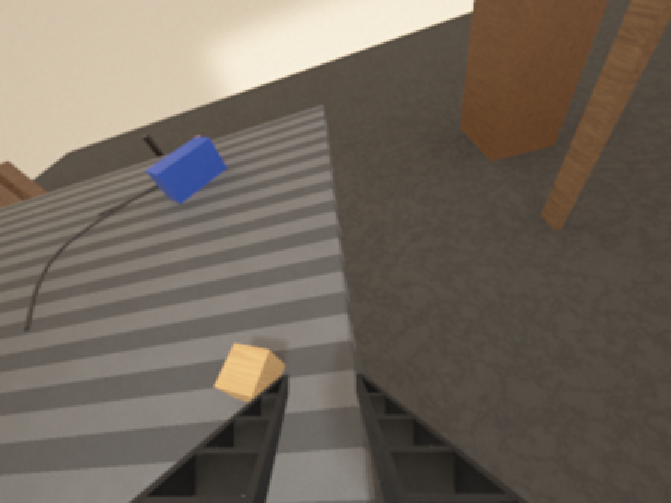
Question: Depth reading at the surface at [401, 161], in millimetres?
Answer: 1837

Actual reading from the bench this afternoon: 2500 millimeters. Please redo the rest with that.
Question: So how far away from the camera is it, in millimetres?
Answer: 2500

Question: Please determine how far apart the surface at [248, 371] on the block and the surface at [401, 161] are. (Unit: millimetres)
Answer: 2524

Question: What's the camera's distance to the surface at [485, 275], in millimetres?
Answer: 1561

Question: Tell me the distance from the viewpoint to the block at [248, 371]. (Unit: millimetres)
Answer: 257

